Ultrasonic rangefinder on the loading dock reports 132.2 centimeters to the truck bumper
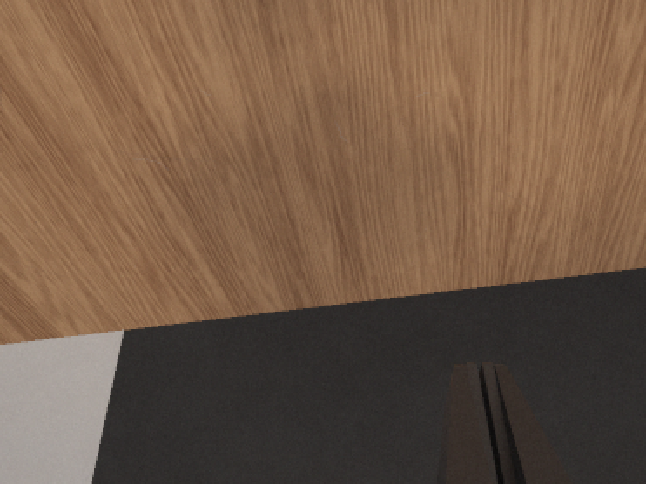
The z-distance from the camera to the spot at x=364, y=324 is 72.8 centimeters.
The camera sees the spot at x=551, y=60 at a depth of 31.8 centimeters.
